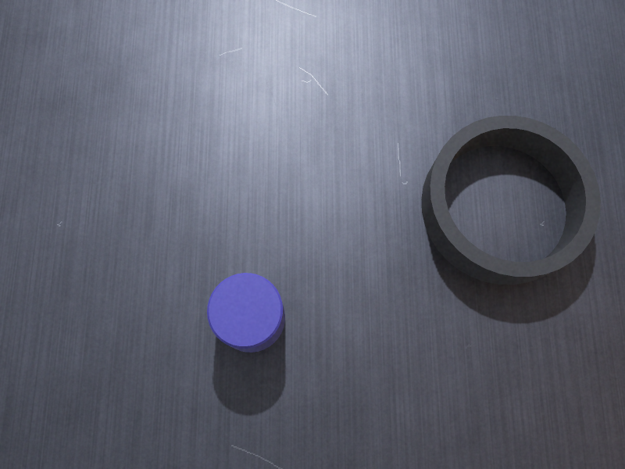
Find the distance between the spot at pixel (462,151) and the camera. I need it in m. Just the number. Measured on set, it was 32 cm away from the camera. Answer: 0.32
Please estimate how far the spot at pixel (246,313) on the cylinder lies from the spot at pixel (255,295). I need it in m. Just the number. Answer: 0.009
